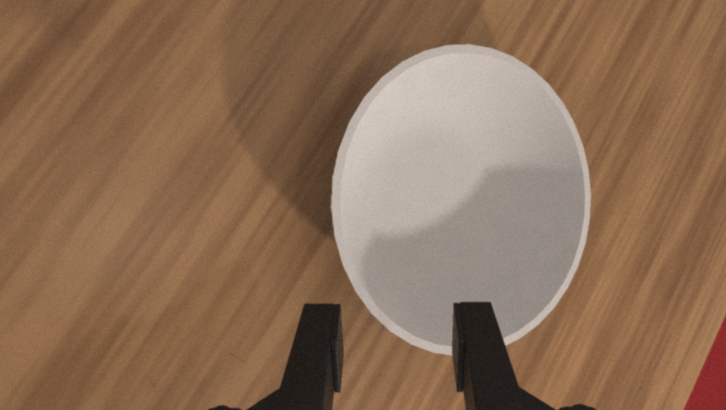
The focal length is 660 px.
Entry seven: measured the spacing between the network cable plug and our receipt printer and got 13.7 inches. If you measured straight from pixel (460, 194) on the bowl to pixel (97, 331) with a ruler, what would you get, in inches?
5.6

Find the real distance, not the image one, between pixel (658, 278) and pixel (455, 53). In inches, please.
6.7

